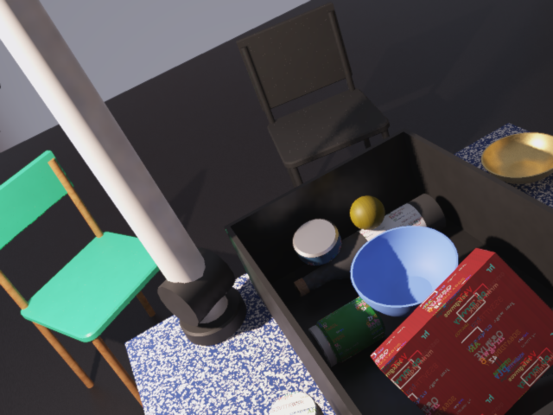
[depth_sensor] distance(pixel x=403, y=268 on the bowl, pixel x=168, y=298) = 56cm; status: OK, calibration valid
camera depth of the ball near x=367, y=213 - 133.6cm
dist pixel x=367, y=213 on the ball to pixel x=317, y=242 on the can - 13.7cm
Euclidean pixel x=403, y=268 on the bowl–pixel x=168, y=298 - 56cm
